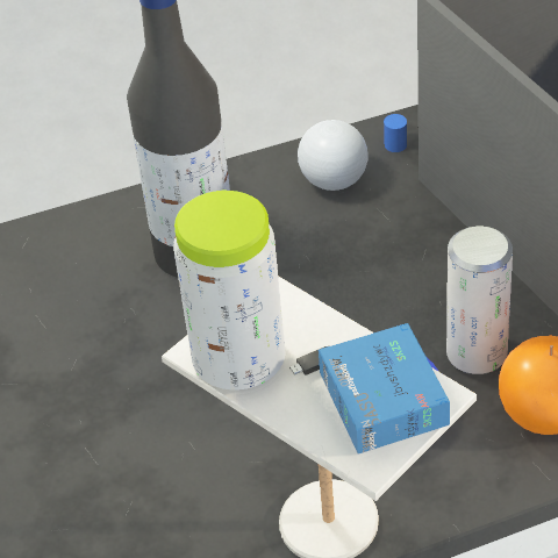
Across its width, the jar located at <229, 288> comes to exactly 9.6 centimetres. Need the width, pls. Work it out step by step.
Physical size = 9.6 cm (from the question)
There's nothing to calculate: the width is 9.6 cm.
